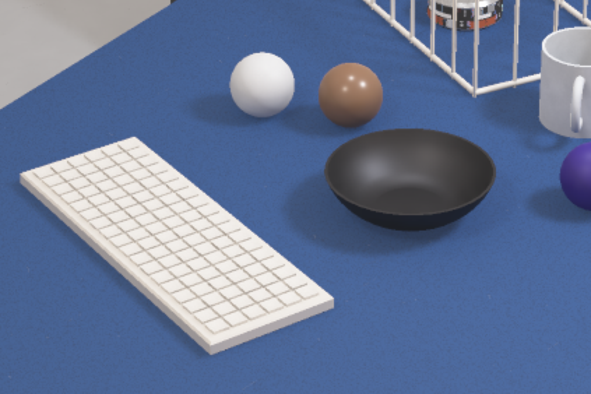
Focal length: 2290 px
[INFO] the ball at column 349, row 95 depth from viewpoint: 2.3 meters
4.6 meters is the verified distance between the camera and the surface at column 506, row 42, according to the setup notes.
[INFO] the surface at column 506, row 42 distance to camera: 4.6 meters
